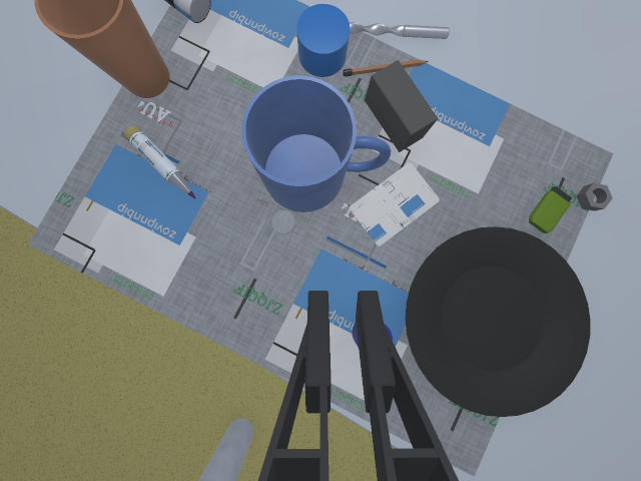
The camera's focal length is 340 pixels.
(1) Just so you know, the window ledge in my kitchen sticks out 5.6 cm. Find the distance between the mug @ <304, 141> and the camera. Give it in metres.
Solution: 0.377 m
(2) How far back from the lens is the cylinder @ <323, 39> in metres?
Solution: 0.348 m
